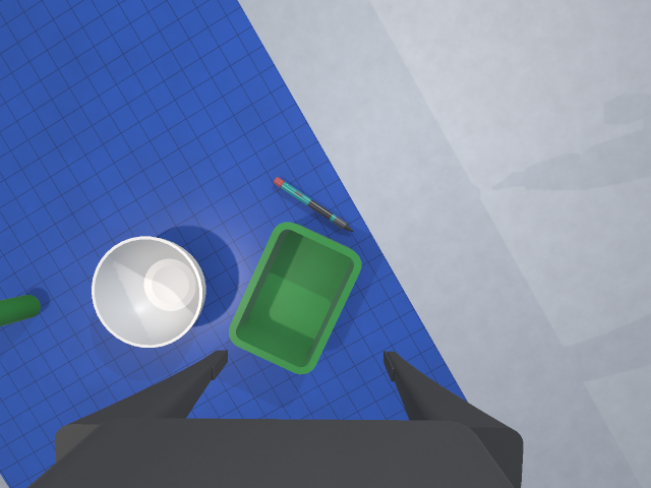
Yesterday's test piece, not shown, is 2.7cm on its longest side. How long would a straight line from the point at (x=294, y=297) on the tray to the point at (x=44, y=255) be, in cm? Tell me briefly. Roughly 30.7cm.
